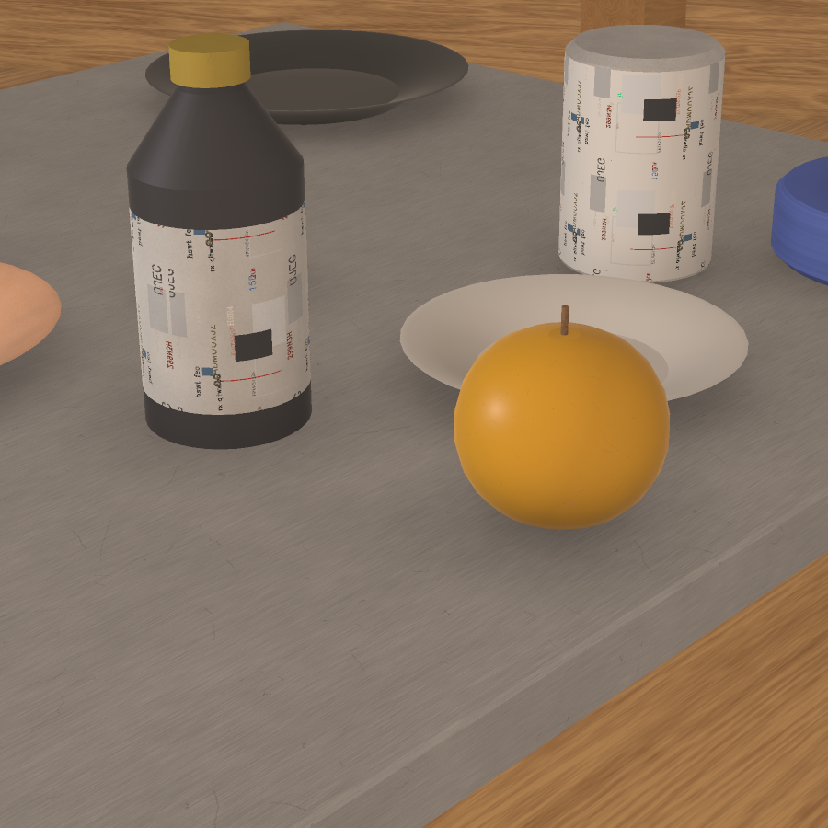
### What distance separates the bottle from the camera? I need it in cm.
~67.2 cm.

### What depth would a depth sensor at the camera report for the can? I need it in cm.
~82.3 cm.

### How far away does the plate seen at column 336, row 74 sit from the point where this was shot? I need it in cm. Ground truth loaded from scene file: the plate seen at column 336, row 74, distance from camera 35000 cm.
35000 cm can't be right. It looks like about 120.5 cm.

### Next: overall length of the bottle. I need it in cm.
~15.8 cm.

